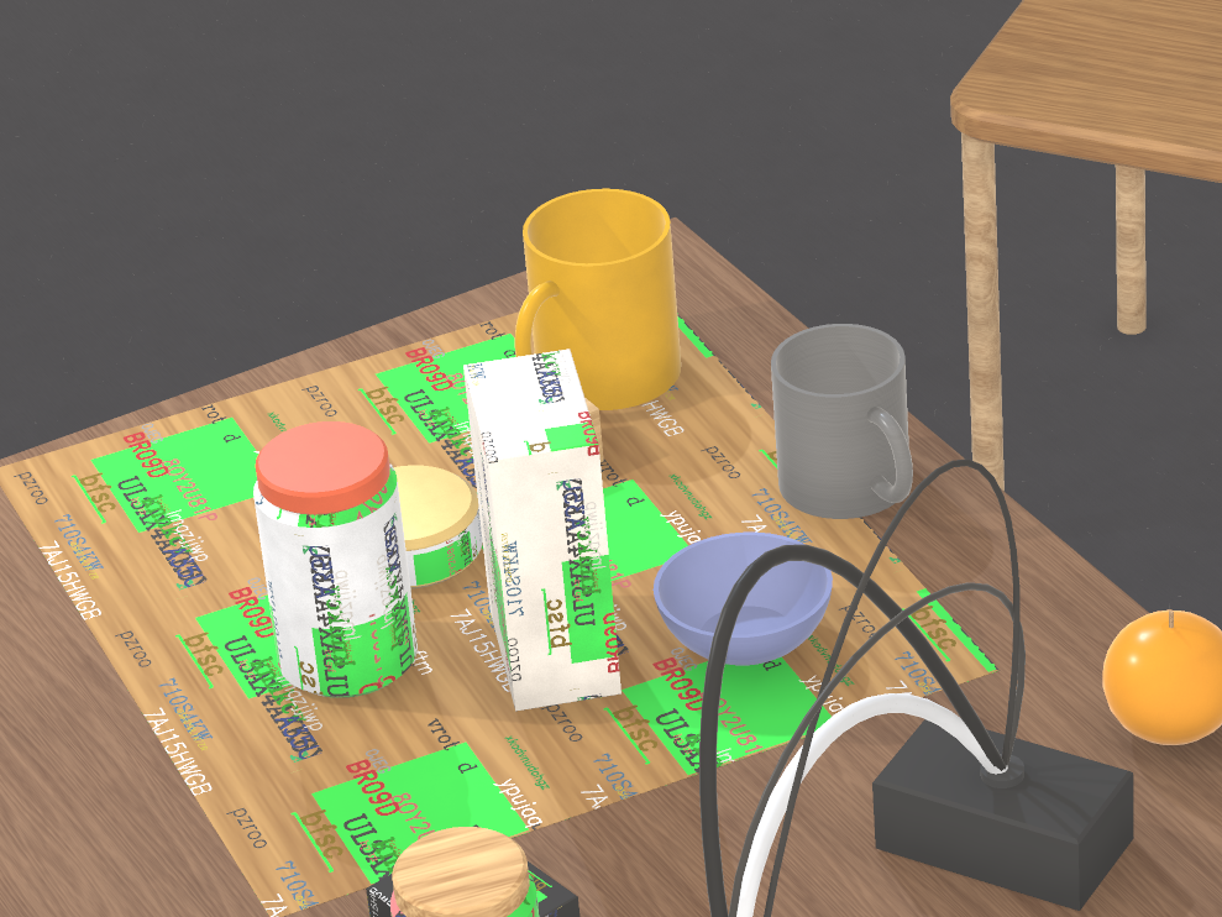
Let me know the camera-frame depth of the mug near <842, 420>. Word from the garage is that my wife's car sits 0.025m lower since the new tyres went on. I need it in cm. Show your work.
Real size ≈ 11.8 cm
Edges: (835, 324), (848, 518)
Size in the image = √((848 − 835)² + (518 − 324)²) = 194 px
Focal length ≈ 4510 px
Depth = focal length × real size ÷ size in the image = 4510 × 11.8 ÷ 194 = 274.3 cm
